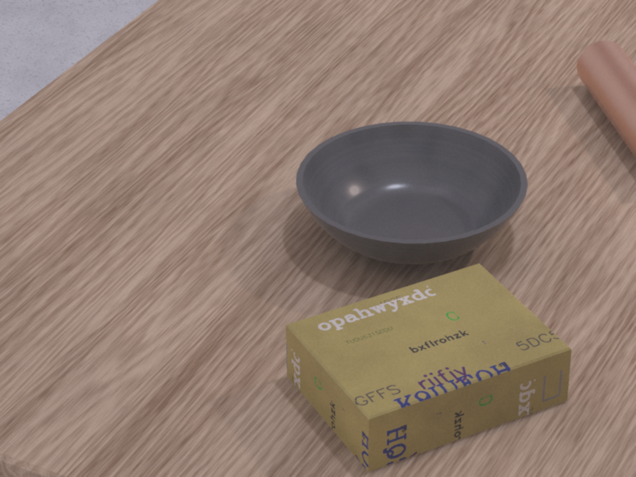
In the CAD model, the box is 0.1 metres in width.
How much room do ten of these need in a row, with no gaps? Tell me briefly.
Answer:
It works out to 1 metre.
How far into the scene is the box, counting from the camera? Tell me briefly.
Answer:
The camera is 0.746 metres from the box.
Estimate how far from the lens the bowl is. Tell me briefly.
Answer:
The camera is 0.898 metres from the bowl.
